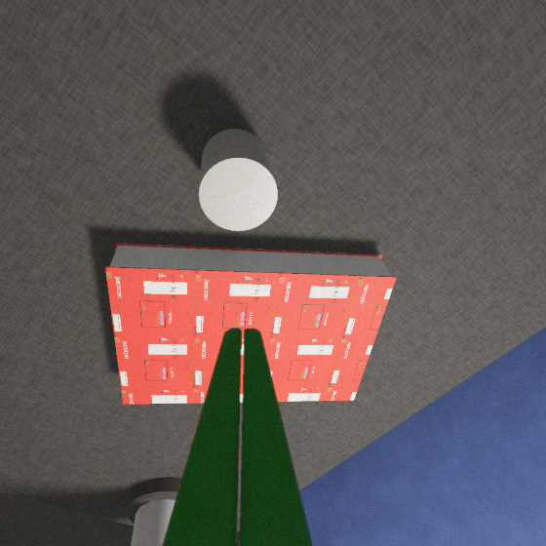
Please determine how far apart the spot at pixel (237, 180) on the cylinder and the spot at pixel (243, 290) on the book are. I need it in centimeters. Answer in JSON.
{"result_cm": 9.7}
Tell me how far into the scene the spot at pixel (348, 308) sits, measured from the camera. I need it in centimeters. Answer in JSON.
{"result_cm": 32.2}
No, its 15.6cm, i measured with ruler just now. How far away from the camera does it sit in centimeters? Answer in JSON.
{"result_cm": 15.6}
